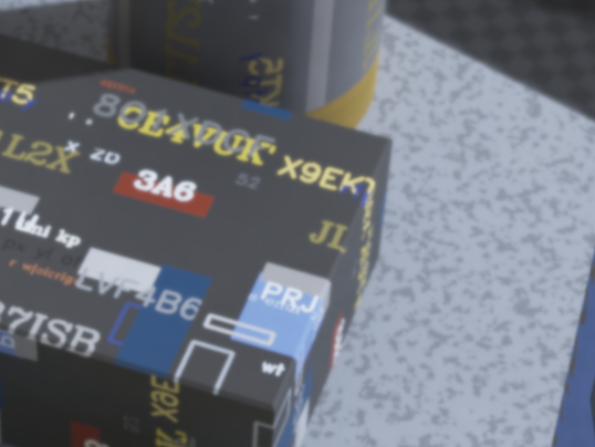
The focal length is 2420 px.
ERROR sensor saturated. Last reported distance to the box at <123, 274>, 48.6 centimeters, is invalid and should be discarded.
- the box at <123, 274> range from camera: 46.3 centimeters
